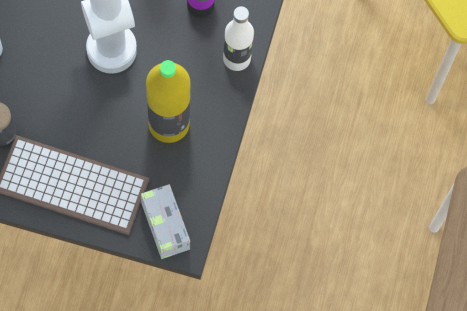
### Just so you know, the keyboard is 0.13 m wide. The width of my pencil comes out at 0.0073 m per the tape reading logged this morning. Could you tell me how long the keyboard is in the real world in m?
0.3 m

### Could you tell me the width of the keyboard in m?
0.13 m

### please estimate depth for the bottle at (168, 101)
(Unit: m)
2.88 m

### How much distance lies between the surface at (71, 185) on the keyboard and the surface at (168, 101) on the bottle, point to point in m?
0.32 m

